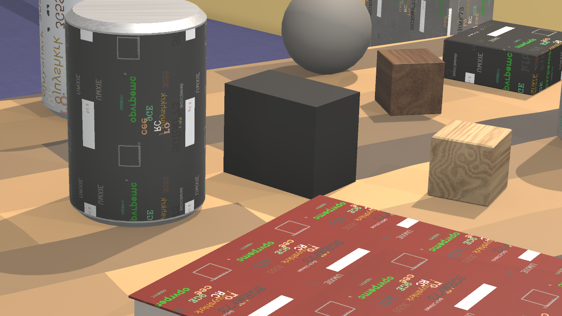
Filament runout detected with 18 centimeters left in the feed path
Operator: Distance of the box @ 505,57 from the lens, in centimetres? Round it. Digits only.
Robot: 96
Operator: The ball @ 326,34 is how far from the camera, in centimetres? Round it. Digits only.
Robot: 95
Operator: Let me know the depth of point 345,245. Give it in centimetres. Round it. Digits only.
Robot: 62
